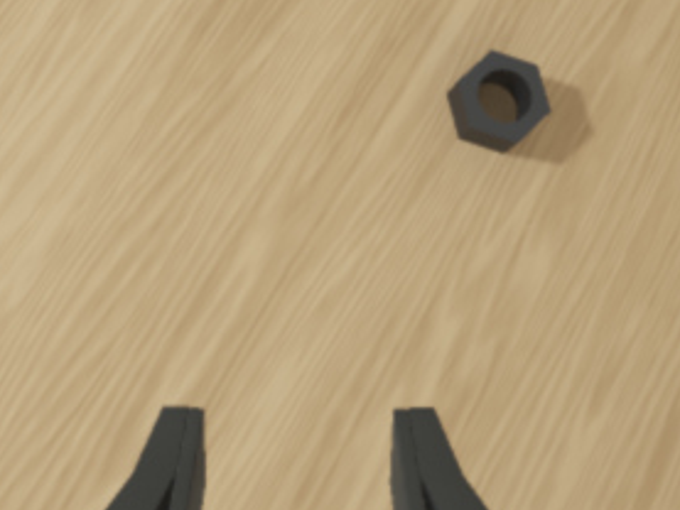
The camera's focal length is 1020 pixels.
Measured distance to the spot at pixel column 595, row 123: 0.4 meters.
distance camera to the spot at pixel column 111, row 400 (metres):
0.35
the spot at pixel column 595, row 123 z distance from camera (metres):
0.4
